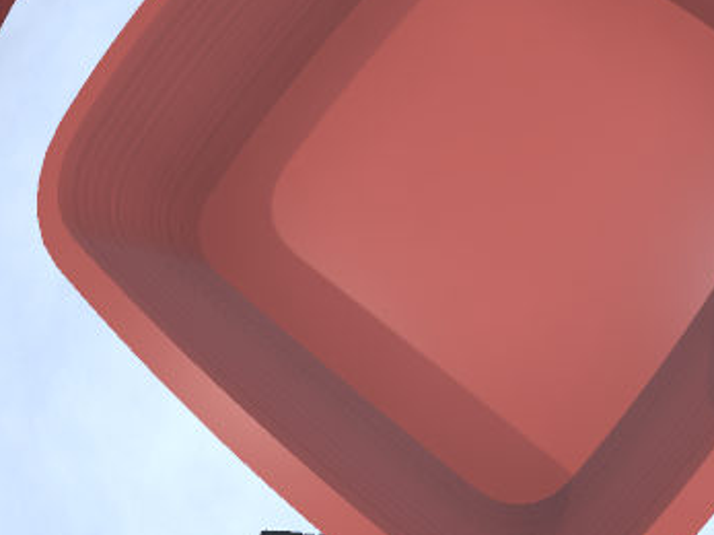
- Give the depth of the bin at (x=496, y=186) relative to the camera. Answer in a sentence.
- The z-distance from the camera to the bin at (x=496, y=186) is 129 millimeters.
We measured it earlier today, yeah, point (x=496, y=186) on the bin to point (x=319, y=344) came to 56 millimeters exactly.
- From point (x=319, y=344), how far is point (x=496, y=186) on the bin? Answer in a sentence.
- Going straight from point (x=496, y=186) on the bin to point (x=319, y=344) covers 56 millimeters.
